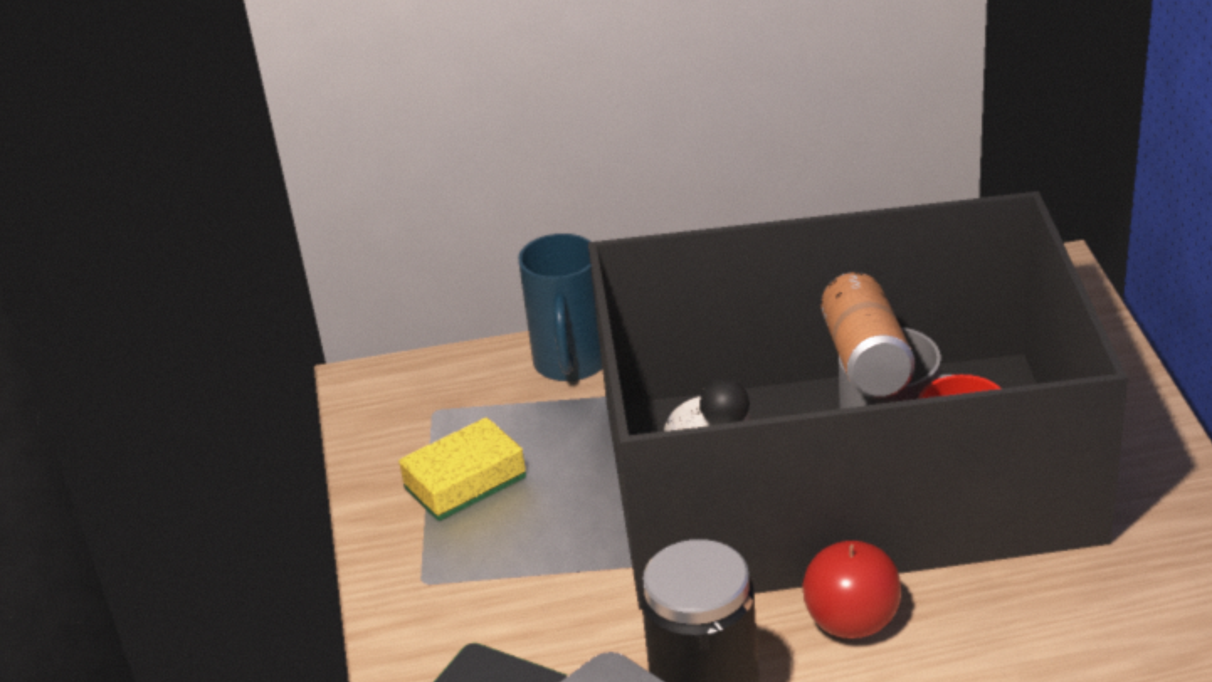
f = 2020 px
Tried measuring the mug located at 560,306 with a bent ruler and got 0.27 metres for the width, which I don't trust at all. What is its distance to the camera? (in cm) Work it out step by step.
Real size ≈ 5.9 cm
Edge pixels: (526, 310), (594, 304)
Size in the image = √((594 - 526)² + (310 - 304)²) = 68 px
Distance from the camera = focal length · real size / size in the image = 2020 · 5.9 / 68 = 175.3 cm
